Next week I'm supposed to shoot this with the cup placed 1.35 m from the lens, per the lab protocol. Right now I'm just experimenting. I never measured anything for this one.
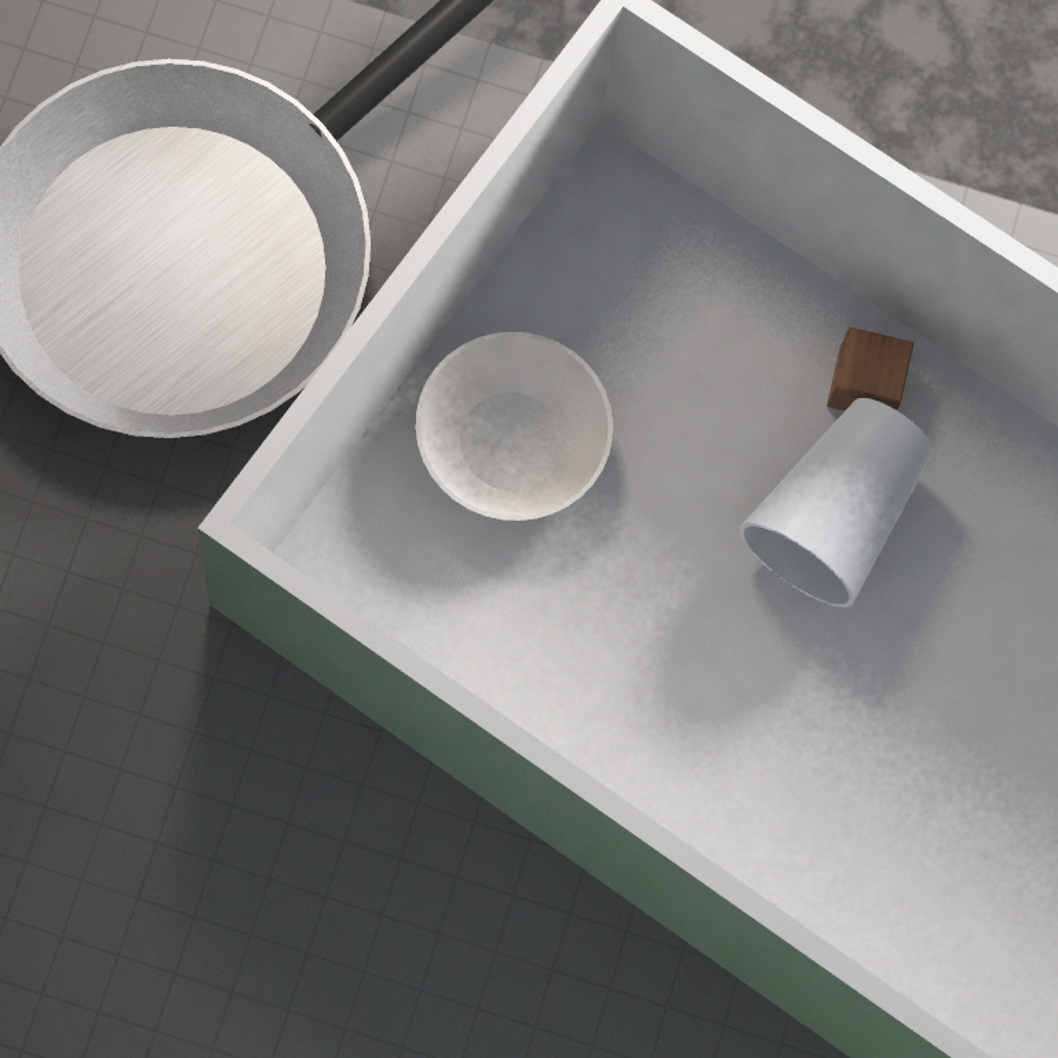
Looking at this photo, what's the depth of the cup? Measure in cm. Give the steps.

True size ~ 12.2 cm
Endpoints: (786, 580), (897, 412)
Size in pixels = sqrt((897 - 786)**2 + (580 - 412)**2) = 201 px
Focal length ~ 3160 px
Distance from the camera = focal length * true size / size in pixels = 3160 * 12.2 / 201 = 191.8 cm
